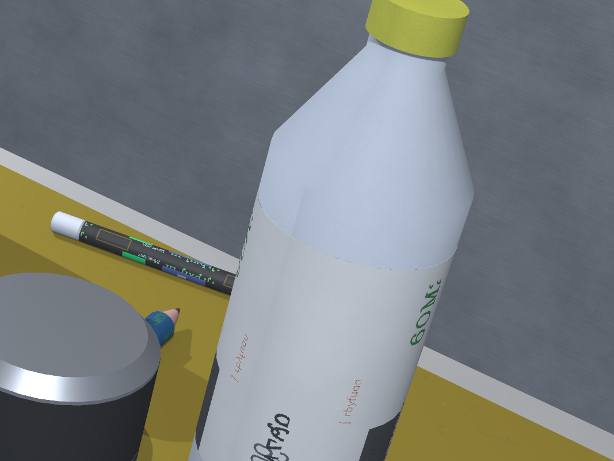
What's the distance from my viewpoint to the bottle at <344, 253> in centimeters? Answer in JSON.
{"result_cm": 45.3}
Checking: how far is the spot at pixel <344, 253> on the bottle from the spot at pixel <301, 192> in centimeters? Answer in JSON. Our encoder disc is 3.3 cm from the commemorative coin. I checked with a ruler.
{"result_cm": 2.3}
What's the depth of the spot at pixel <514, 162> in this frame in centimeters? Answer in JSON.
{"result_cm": 96.9}
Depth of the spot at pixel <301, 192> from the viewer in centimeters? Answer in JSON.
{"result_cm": 45.3}
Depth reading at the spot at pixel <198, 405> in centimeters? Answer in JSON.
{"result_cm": 56.7}
